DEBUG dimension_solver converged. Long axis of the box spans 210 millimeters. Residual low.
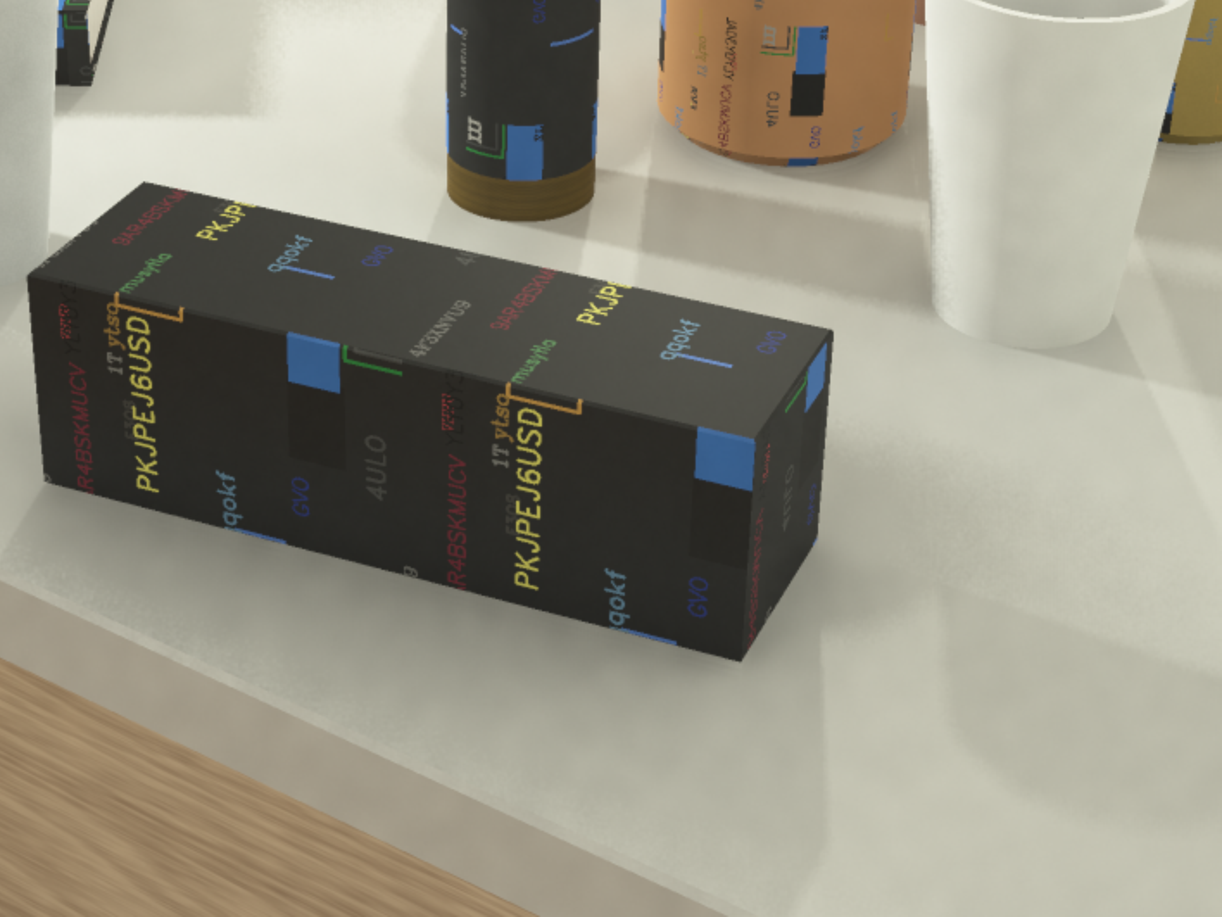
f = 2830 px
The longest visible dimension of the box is 210 millimeters.
